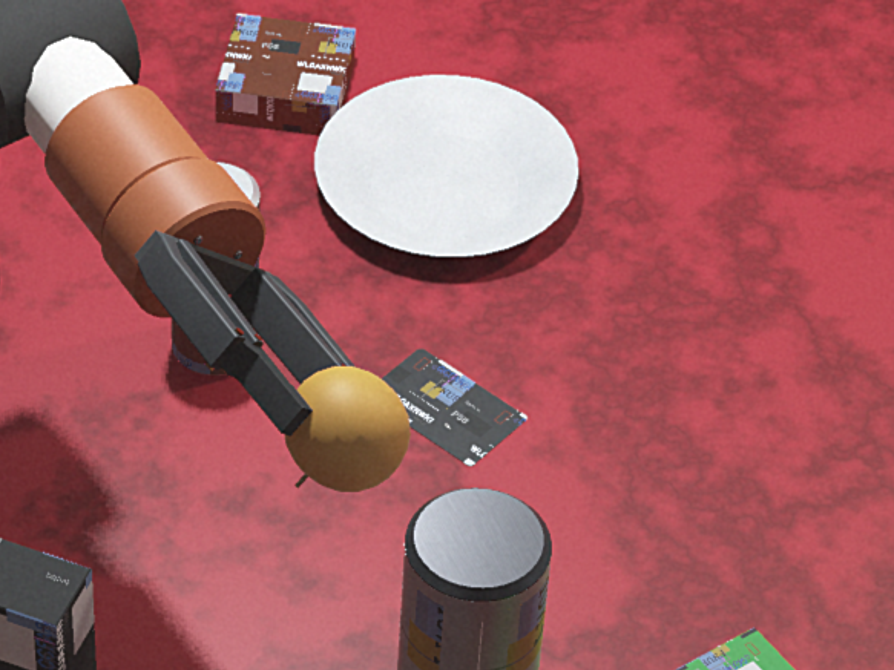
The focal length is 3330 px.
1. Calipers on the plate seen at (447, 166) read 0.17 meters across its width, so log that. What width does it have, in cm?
17
